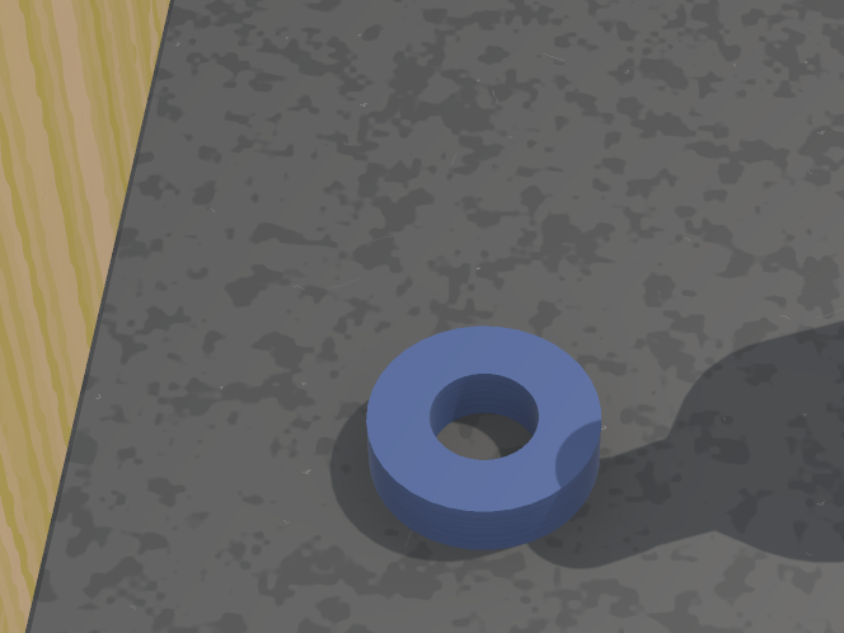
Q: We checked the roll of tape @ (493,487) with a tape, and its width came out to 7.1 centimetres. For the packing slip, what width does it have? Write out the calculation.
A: Real size ≈ 7.1 cm (given)
No estimate is needed, so the answer is 7.1 cm.
